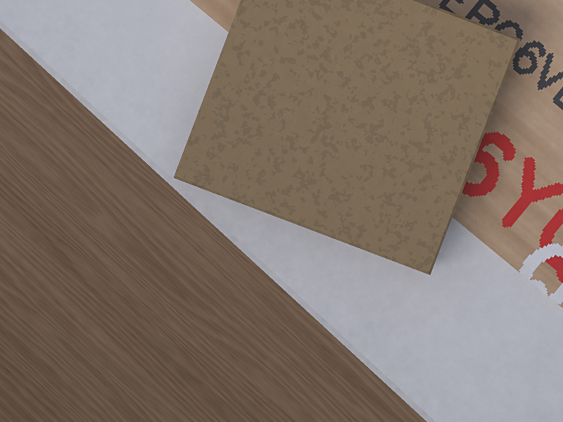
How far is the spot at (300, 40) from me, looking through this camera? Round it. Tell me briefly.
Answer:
101 cm or so.
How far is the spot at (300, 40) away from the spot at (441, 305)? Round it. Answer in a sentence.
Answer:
The distance is about 10 cm.
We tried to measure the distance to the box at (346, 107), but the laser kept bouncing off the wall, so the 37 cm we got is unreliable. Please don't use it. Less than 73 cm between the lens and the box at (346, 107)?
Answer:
Nope
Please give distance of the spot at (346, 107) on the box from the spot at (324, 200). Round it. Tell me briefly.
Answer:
Roughly 3 cm.
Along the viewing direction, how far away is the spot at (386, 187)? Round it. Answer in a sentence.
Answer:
Its depth is about 101 cm.
